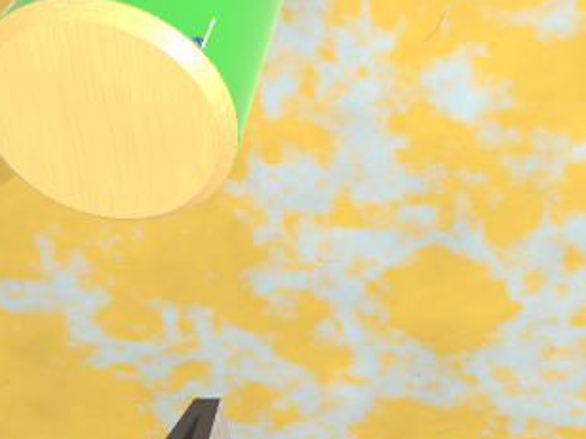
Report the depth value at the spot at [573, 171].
0.383 m.
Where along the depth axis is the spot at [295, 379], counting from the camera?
0.481 m.
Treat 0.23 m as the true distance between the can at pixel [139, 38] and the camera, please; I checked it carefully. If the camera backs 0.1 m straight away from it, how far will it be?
0.33 m.
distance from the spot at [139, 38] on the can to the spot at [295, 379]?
0.276 m.
